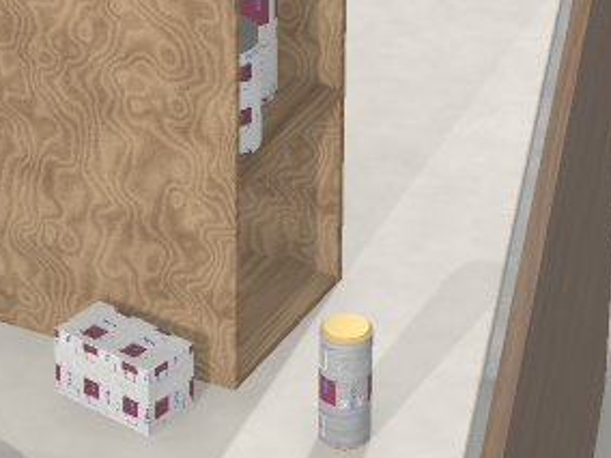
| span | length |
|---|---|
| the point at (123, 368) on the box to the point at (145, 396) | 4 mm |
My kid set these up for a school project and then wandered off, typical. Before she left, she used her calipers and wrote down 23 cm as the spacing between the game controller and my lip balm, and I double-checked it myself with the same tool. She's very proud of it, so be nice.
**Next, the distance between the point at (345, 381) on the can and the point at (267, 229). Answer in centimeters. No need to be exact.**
I get 37 cm.

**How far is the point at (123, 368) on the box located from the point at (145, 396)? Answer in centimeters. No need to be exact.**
4 mm can't be right. It looks like about 4 cm.

